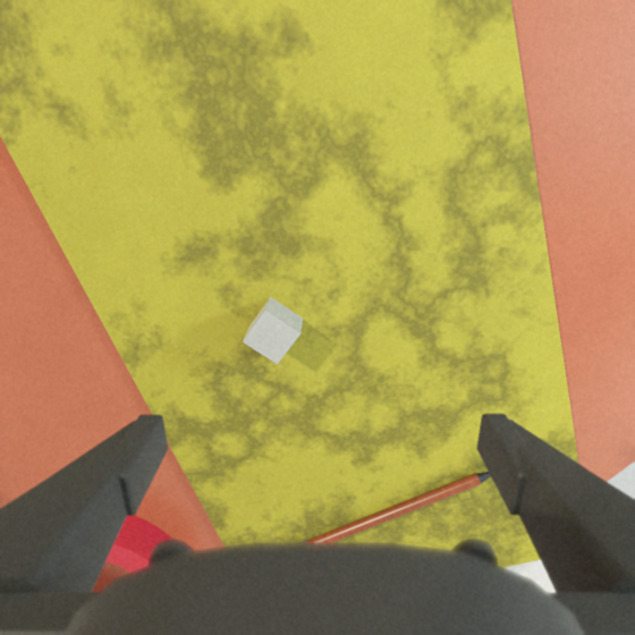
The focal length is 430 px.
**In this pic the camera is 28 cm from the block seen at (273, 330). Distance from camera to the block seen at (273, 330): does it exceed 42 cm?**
No.

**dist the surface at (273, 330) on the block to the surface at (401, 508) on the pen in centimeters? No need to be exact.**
I get 19 cm.

